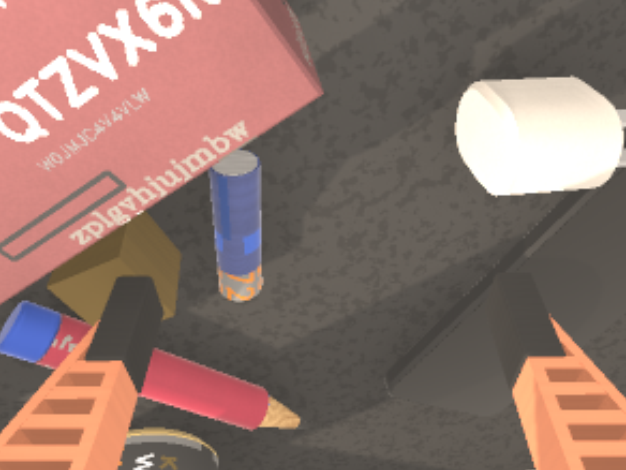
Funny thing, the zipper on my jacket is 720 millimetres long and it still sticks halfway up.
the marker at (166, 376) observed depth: 188 millimetres
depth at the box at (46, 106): 81 millimetres
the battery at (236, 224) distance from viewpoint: 143 millimetres
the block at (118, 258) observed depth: 131 millimetres
